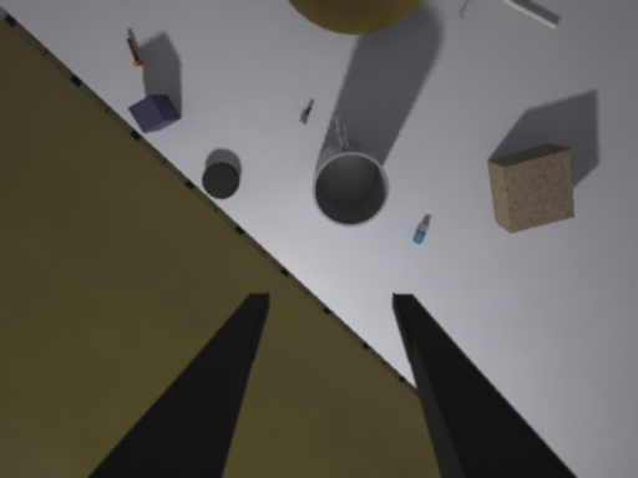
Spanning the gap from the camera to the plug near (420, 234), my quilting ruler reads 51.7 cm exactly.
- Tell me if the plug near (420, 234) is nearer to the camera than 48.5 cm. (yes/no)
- no
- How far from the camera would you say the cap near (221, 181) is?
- ~49.4 cm
